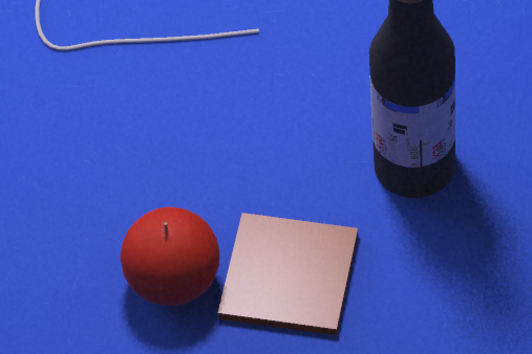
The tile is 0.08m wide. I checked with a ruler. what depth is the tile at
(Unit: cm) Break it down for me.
Physical size ≈ 8.0 cm (your figure)
Endpoints: (230, 265), (347, 281)
Size in pixels = √((347 - 230)² + (281 - 265)²) = 118 px
Focal length ≈ 2880 px
Depth = focal length · physical size / size in pixels = 2880 · 8.0 / 118 = 195.3 cm
